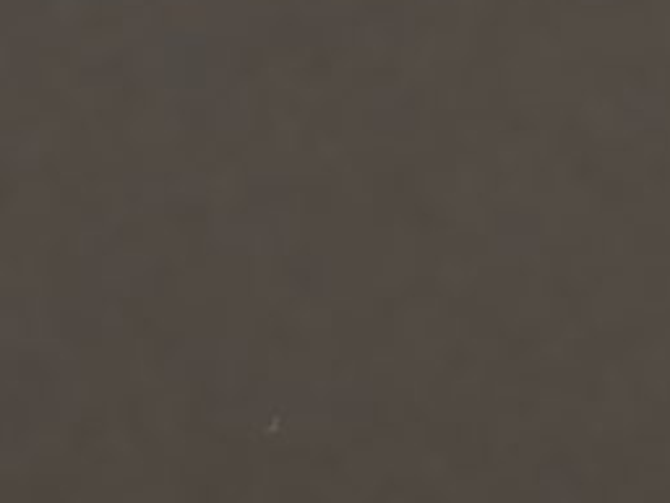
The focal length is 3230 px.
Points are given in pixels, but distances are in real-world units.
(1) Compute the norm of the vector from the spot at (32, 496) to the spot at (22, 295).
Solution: 0.6 inches.
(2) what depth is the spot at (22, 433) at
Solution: 8.6 inches.
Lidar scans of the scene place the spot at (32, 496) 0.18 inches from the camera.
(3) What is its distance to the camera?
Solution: I think there's been a mix-up: it looks like 8.6 inches, not 0.18 inches.
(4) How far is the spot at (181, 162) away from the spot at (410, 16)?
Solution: 0.7 inches.
